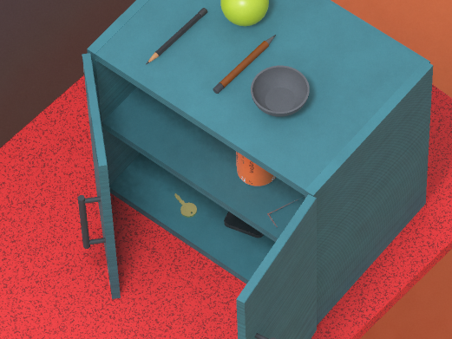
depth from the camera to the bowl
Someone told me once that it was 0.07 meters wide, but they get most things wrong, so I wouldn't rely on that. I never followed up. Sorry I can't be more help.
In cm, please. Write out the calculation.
Real span ≈ 8.8 cm
Edges: (251, 91), (309, 91)
Span in the image = 309 - 251 = 58 px
Focal length ≈ 3020 px
Distance from the camera = focal length · real span / span in the image = 3020 · 8.8 / 58 = 458.2 cm
